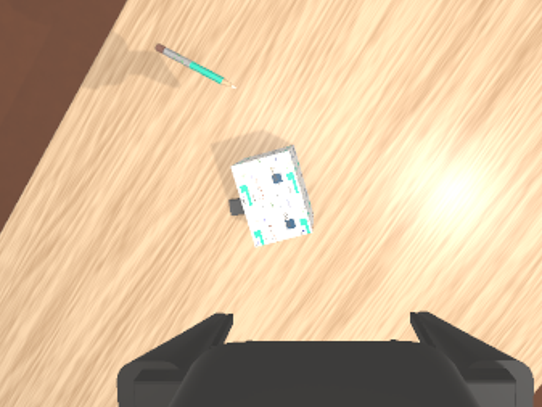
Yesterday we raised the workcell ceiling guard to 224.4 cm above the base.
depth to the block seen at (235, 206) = 51.7 cm
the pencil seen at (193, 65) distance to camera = 48.5 cm
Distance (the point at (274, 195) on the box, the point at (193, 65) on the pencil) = 19.4 cm
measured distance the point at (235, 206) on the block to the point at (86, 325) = 27.7 cm
